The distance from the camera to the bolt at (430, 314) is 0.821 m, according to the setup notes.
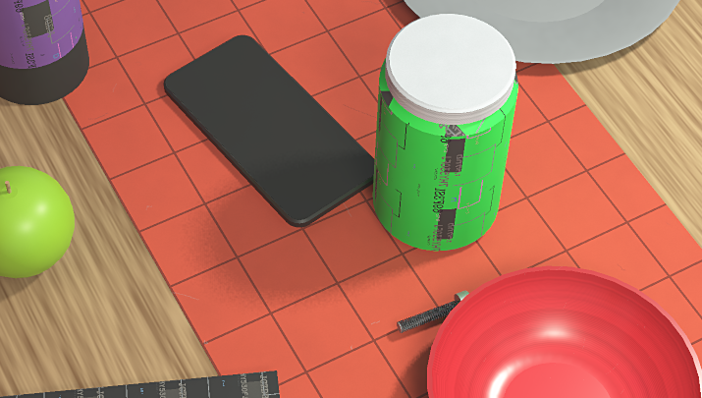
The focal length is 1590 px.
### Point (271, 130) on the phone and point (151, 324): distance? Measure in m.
I get 0.136 m.

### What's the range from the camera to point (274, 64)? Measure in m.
The camera is 0.919 m from point (274, 64).

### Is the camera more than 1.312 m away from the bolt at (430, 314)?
No.

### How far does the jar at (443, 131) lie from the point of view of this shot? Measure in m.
The depth is 0.767 m.

